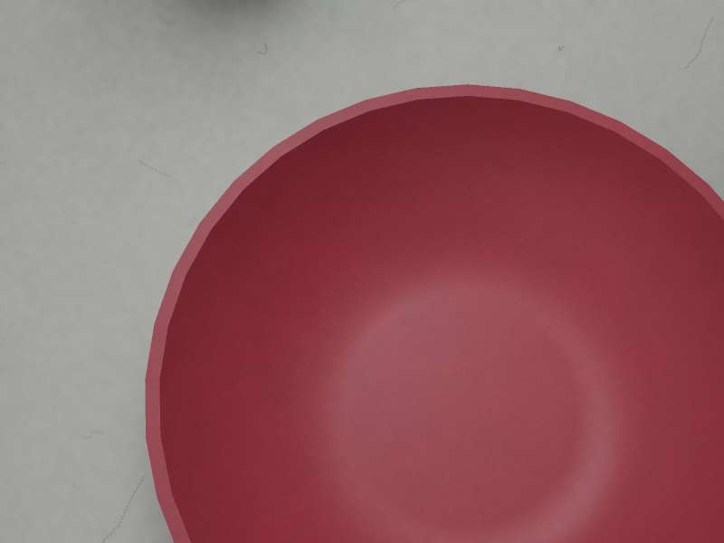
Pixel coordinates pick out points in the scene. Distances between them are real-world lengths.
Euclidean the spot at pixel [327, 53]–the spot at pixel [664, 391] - 12.8 cm
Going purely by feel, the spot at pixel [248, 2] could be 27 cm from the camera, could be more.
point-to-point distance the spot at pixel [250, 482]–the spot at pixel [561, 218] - 9.8 cm
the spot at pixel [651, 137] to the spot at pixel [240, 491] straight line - 14.5 cm
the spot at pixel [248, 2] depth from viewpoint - 25.1 cm
